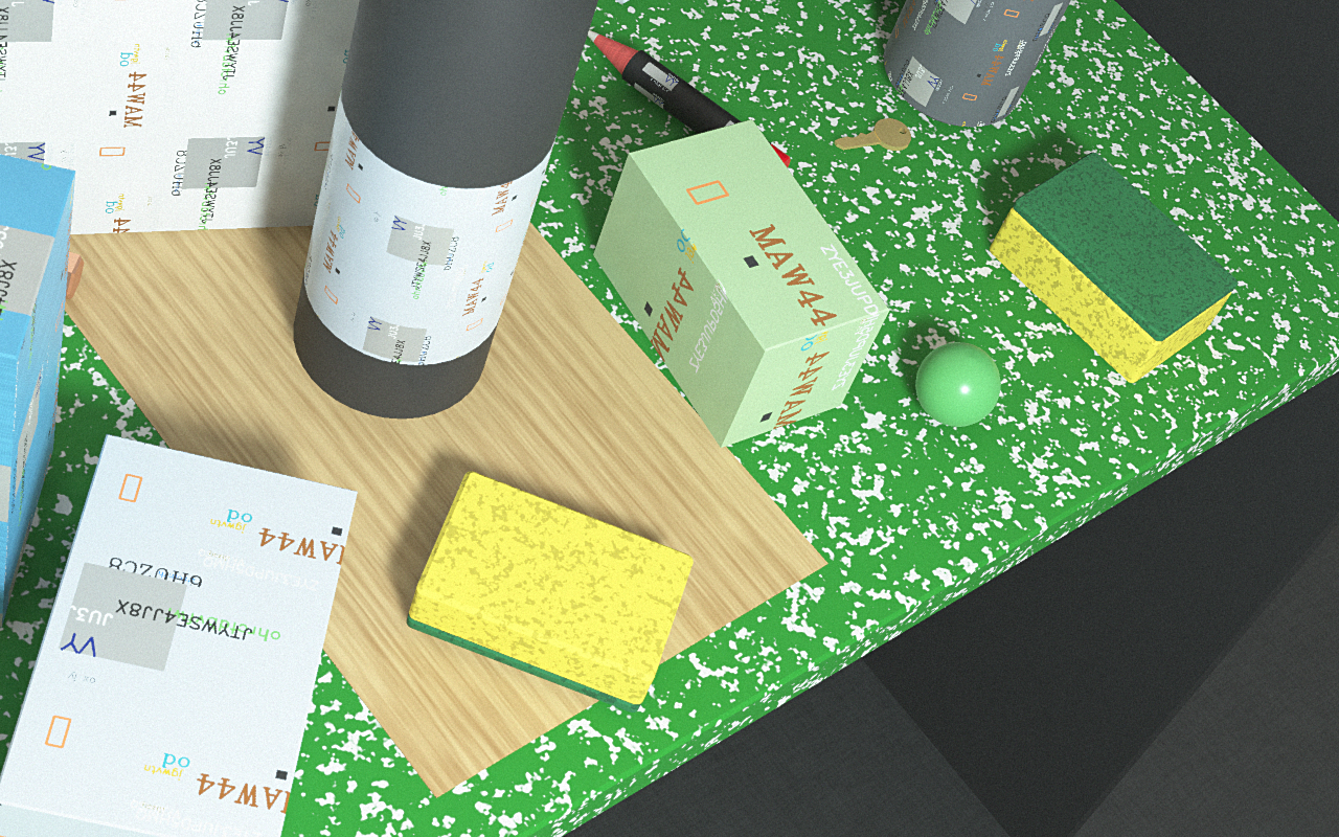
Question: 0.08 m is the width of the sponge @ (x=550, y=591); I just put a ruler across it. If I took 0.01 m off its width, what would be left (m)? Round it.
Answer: 0.07 m.

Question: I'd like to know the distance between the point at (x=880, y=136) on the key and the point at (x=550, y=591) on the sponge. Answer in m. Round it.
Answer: 0.41 m.

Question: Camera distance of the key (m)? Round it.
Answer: 1.38 m.

